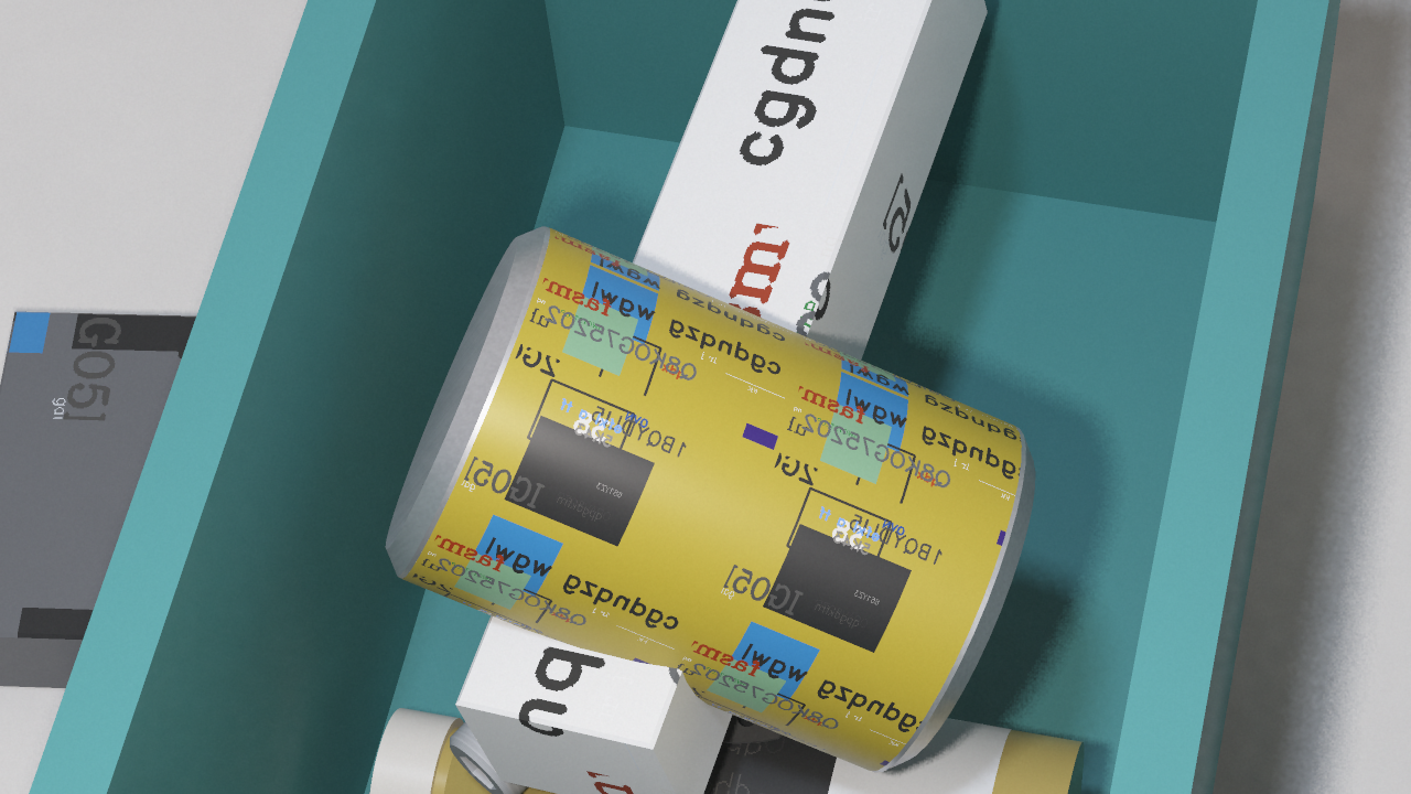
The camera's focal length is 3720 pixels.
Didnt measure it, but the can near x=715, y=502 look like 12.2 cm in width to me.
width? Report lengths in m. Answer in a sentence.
In reality, the can near x=715, y=502 is 0.07m wide.

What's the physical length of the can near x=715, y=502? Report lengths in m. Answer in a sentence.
Along its longest axis, the can near x=715, y=502 measures 0.119m.

